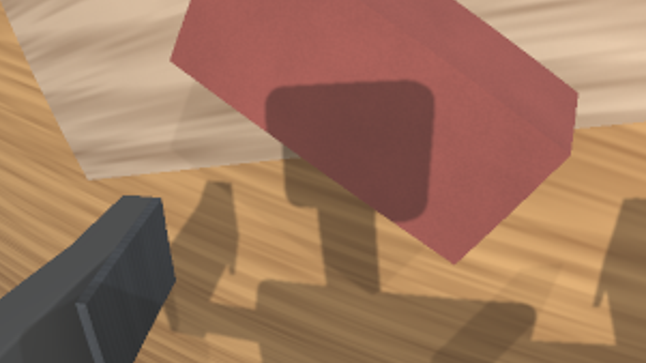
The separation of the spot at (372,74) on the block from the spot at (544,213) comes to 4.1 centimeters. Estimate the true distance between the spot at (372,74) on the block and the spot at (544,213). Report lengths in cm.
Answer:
4.1 centimeters.
